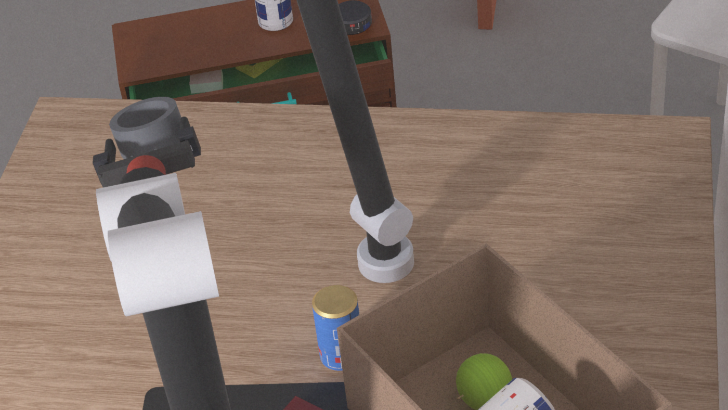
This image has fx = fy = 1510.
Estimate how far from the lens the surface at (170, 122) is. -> Depth: 2.09m.
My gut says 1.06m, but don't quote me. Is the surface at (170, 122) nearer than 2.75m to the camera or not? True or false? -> True.
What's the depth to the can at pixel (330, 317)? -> 2.15m.
